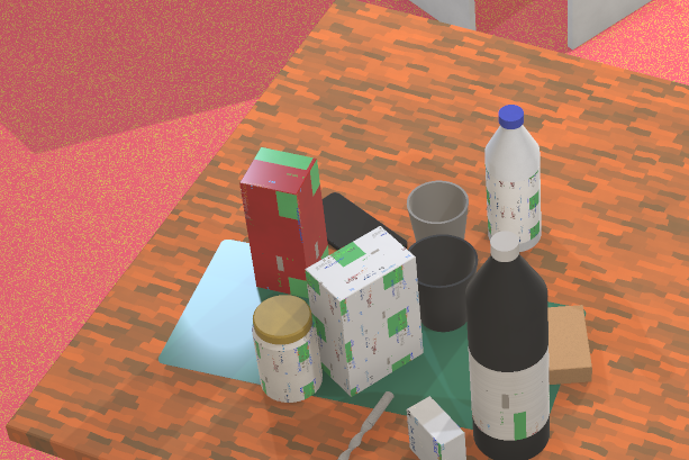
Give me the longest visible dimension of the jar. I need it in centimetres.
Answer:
13 centimeters
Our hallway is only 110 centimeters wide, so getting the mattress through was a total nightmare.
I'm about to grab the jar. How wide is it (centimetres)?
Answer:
7 centimeters
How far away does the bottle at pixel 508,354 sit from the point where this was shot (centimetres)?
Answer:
218 centimeters
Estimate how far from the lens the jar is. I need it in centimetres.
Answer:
231 centimeters
